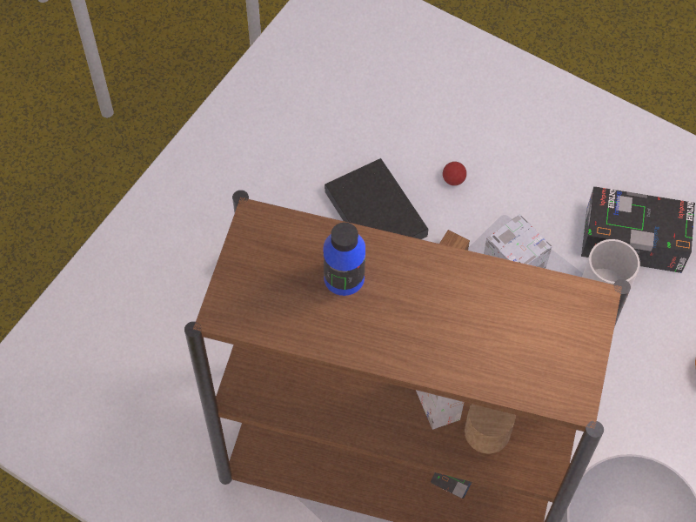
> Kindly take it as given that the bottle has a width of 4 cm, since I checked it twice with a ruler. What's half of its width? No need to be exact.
It works out to 2 cm.
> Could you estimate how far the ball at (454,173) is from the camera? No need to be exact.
It's 191 cm away.
